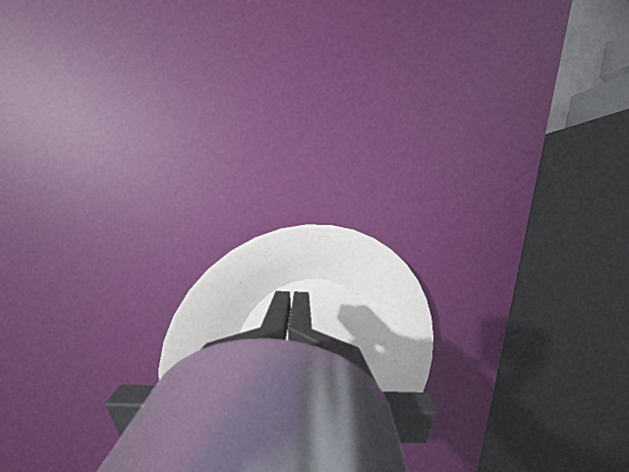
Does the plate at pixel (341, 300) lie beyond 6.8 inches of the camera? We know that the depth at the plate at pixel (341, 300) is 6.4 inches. nope
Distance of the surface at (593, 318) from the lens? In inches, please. Depth: 13.6 inches.
